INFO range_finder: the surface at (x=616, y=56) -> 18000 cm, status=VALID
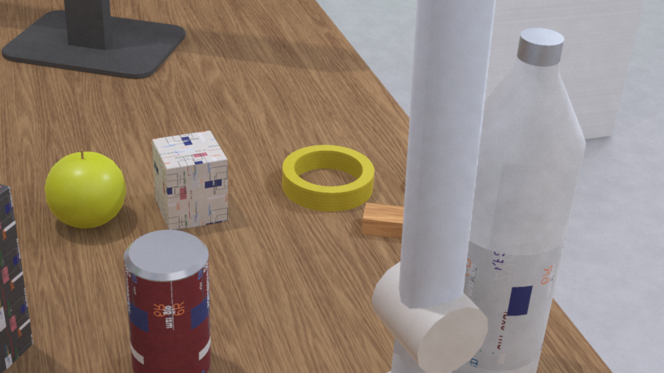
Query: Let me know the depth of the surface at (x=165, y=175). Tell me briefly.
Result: Approximately 95.8 cm.
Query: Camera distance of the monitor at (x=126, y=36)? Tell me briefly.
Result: Looks like 136.9 cm.
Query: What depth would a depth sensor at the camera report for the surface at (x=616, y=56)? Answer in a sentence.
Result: That 18000 cm doesn't fit this picture. I'd estimate 266.7 cm.
